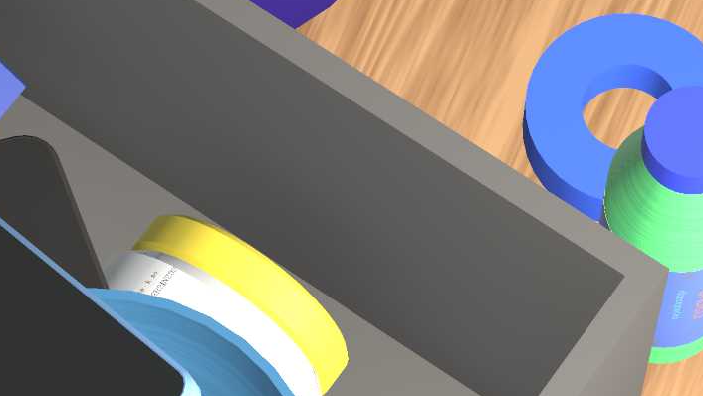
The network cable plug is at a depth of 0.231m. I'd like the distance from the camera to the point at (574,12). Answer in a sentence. I'd estimate 1.311m.
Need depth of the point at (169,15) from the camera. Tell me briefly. Roughly 1.146m from the viewpoint.
